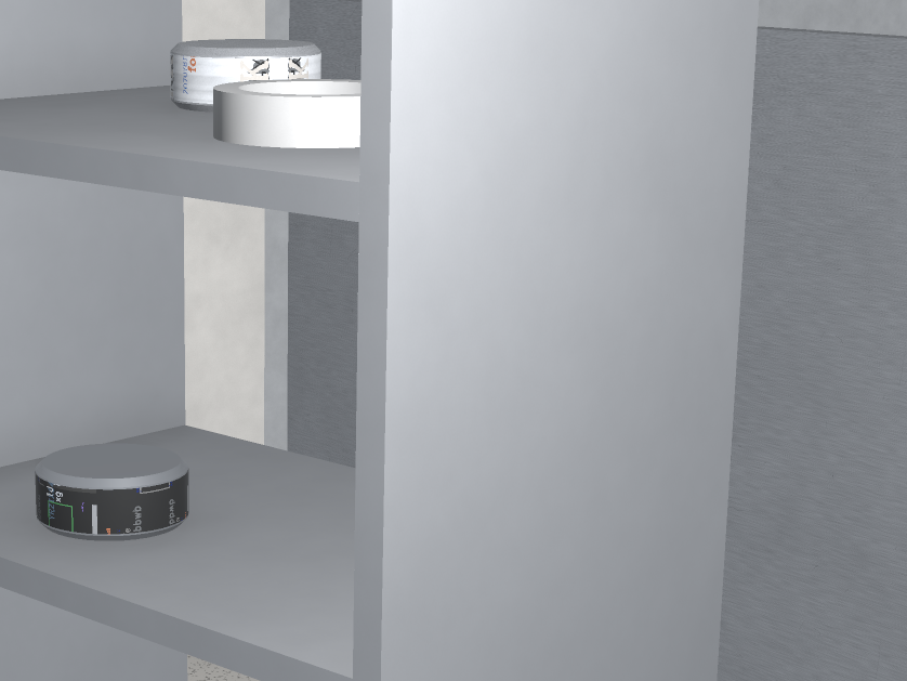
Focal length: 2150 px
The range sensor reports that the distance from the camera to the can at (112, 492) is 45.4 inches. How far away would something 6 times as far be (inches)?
272.4
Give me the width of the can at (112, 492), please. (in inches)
3.3
